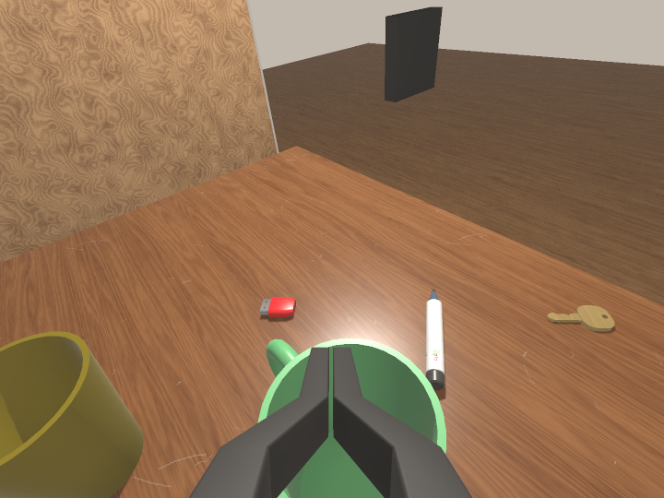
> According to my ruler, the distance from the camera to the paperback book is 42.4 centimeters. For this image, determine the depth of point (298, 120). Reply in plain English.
Point (298, 120) has a depth from the camera of 277 centimeters.
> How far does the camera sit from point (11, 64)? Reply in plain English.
The z-distance from the camera to point (11, 64) is 38 centimeters.
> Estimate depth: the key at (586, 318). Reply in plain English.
The key at (586, 318) is at a depth of 24.9 centimeters.
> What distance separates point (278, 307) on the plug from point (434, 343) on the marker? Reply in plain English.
As the crow flies, point (278, 307) on the plug to point (434, 343) on the marker is 12.9 centimeters.
